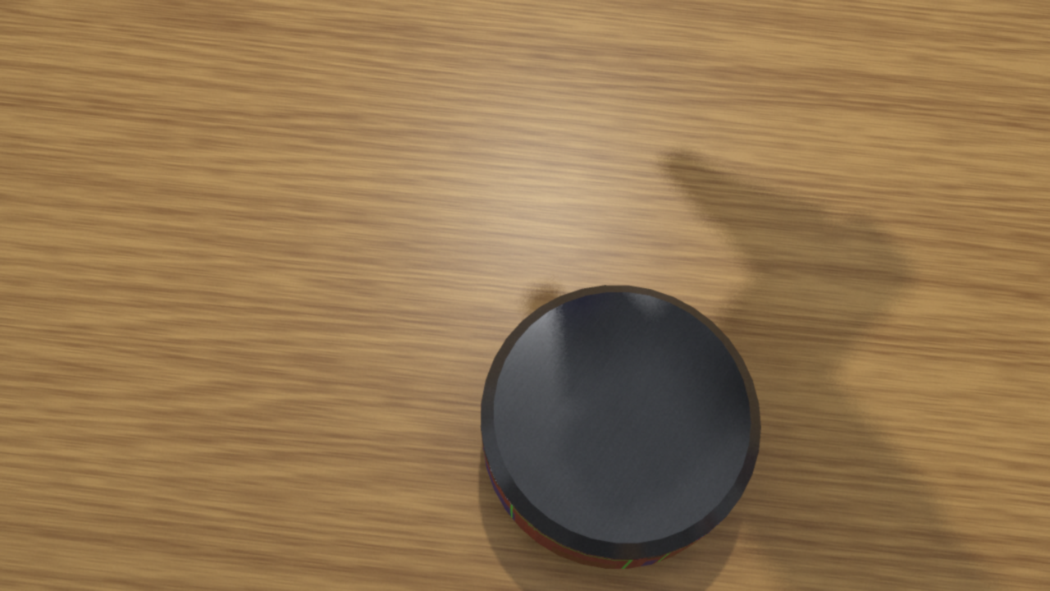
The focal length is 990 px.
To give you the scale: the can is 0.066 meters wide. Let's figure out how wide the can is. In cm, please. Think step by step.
Physical span ≈ 6.6 cm (given)
Answer: 6.6 cm
